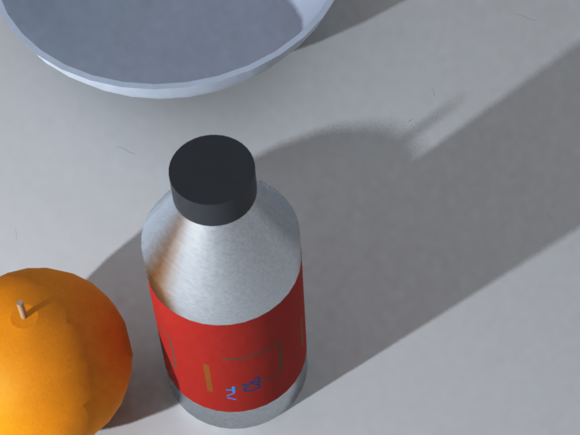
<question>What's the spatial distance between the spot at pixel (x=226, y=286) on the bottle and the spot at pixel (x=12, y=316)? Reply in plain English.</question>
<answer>I get 9.2 cm.</answer>
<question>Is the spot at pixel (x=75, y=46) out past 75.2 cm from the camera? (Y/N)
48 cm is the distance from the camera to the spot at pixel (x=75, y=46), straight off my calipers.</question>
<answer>N</answer>
